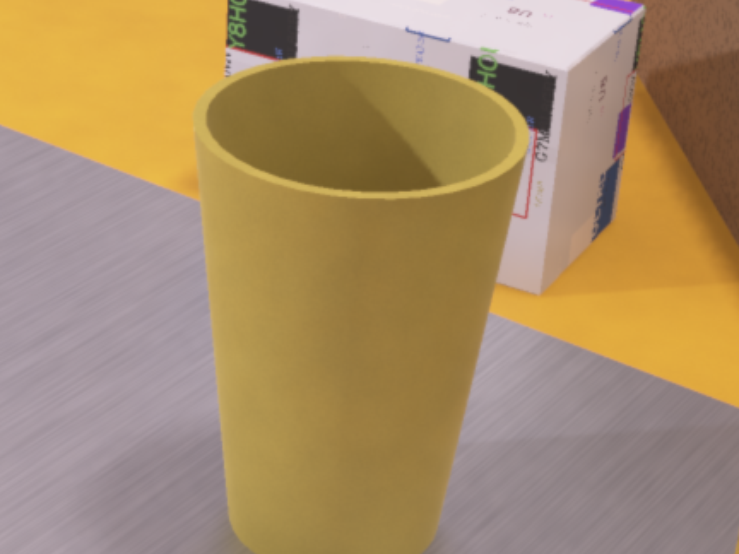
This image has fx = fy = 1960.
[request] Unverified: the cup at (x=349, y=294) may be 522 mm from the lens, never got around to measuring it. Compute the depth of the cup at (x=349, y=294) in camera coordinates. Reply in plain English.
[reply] Roughly 427 mm.
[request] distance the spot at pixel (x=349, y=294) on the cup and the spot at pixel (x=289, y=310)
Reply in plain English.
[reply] About 15 mm apart.
